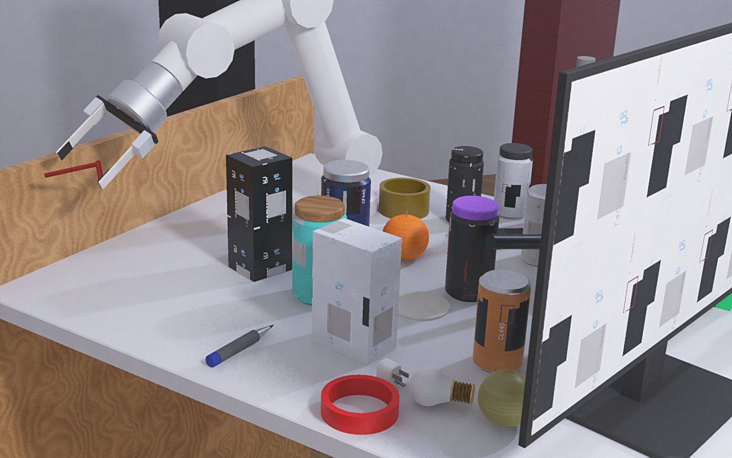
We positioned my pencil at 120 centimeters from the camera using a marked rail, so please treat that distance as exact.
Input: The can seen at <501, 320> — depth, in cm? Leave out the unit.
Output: 122.8
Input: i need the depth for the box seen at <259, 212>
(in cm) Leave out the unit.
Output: 145.3
